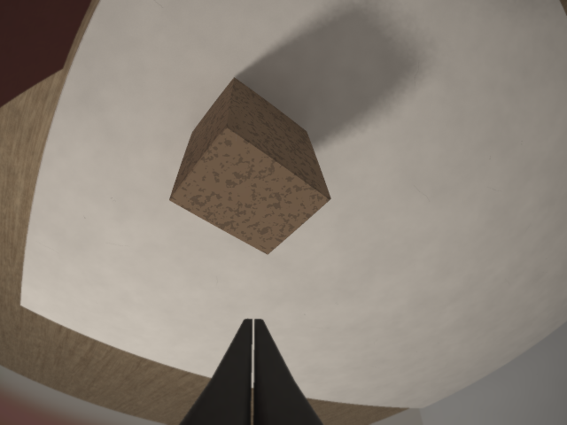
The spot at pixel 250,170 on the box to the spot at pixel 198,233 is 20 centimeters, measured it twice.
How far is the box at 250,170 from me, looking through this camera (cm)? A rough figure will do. 20
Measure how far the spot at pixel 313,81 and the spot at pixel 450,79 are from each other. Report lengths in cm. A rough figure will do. 14
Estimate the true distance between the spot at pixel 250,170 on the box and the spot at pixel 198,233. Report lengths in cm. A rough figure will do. 20
